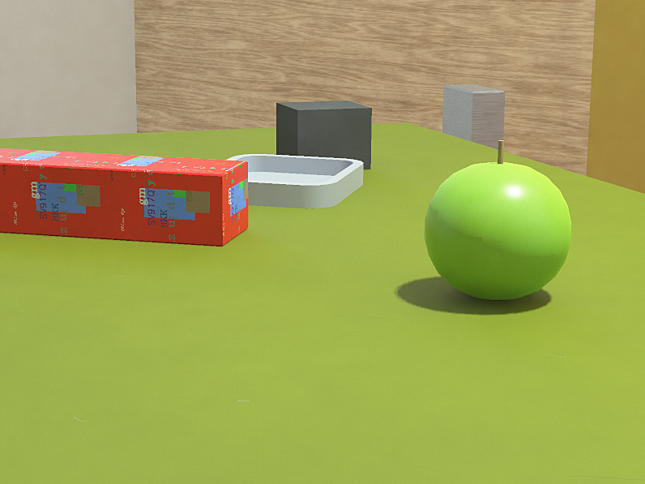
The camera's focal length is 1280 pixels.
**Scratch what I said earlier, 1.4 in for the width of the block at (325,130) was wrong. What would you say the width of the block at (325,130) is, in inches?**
~1.6 in

